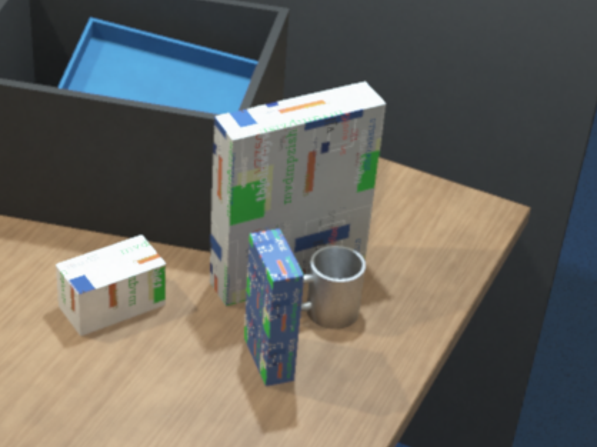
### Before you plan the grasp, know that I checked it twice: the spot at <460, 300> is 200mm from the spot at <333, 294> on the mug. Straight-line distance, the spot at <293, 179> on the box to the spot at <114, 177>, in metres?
It comes to 0.27 metres.

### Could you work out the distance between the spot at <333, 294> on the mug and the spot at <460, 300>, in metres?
I'll go with the given 0.2 metres.

